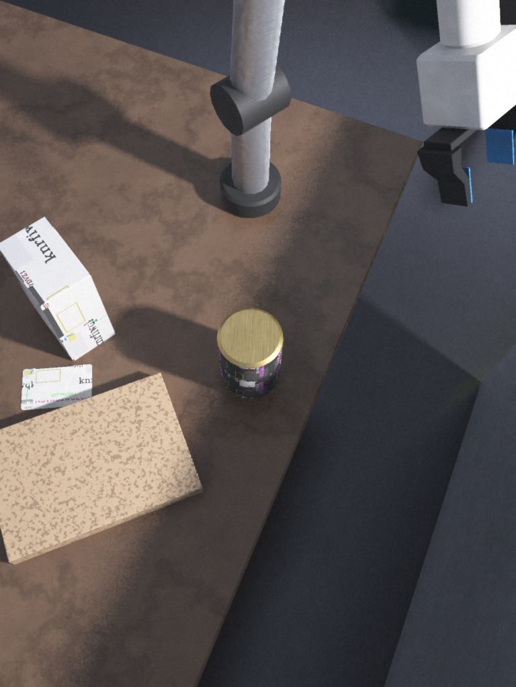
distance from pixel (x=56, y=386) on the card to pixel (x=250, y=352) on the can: 26.5 cm
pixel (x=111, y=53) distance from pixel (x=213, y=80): 16.8 cm
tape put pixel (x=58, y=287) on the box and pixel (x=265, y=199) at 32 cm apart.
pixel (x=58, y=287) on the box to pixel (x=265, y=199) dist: 32 cm
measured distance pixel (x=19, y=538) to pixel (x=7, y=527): 1.8 cm
